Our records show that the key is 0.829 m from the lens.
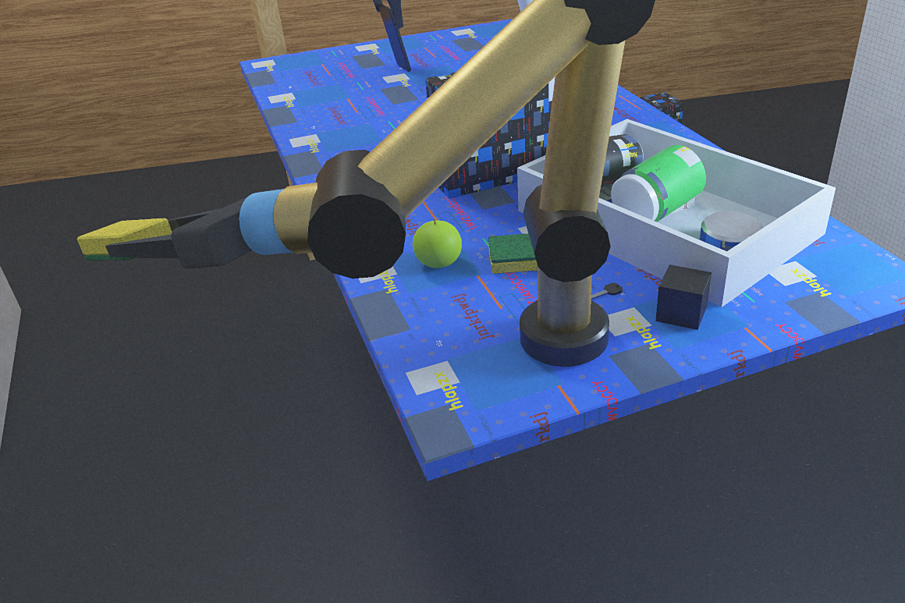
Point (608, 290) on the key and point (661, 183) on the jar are 0.141 m apart.
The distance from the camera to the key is 0.829 m.
